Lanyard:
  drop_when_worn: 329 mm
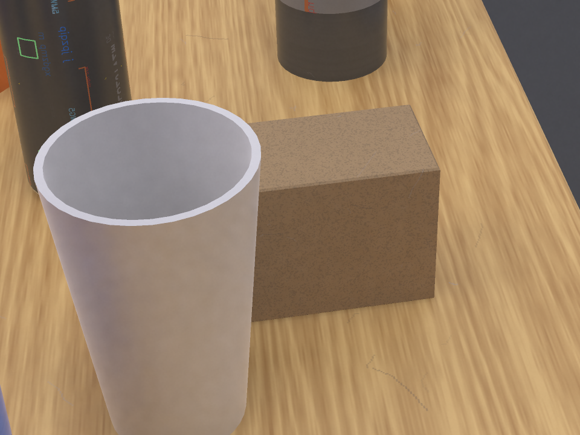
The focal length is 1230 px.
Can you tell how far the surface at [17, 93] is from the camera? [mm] Along the camera's viewing axis, the surface at [17, 93] is 539 mm out.
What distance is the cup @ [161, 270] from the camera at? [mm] The cup @ [161, 270] sits 381 mm from the camera.
